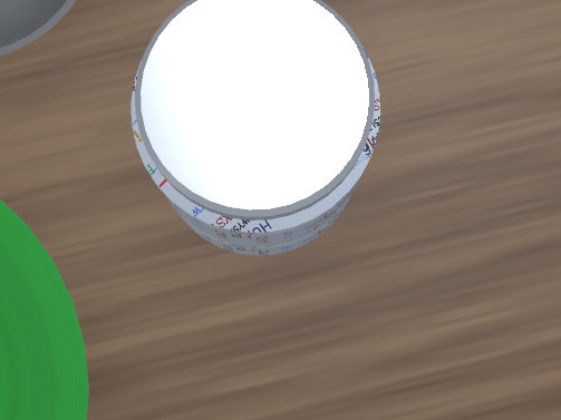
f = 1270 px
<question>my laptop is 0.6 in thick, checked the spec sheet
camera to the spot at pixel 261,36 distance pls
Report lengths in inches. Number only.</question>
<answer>15.4</answer>
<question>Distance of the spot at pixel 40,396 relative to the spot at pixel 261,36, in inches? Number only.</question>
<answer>7.4</answer>
